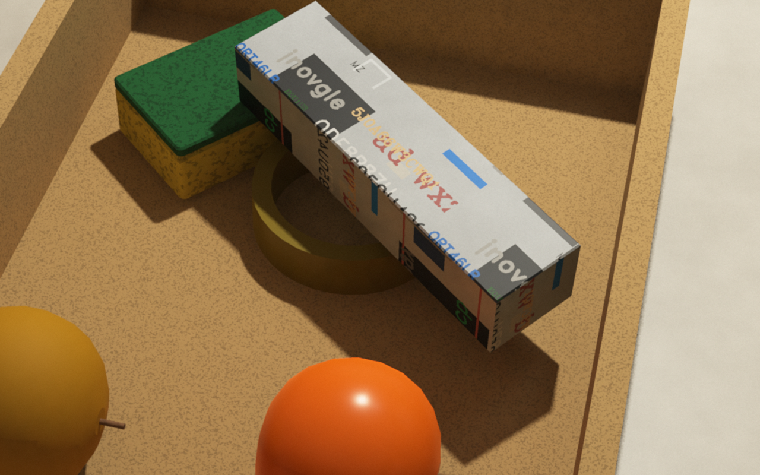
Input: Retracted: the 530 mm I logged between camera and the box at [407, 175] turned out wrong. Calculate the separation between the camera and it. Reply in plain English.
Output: Measured from the camera, the box at [407, 175] is 686 mm away.
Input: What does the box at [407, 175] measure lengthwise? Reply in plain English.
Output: The span of the box at [407, 175] along its longest direction is 188 mm.
